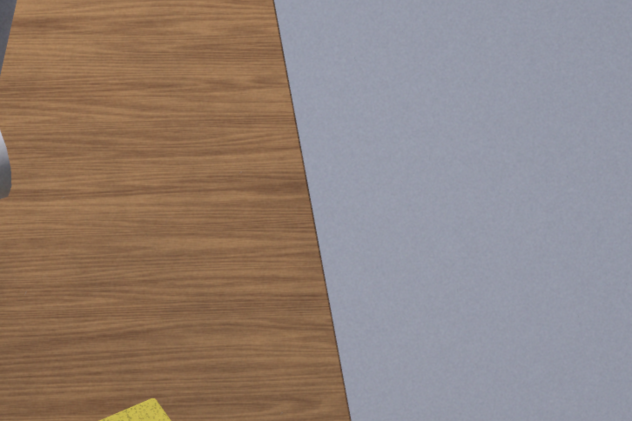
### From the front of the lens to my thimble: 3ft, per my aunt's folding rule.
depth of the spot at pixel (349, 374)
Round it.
roughly 13ft

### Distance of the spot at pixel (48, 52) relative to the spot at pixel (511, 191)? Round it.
roughly 3ft

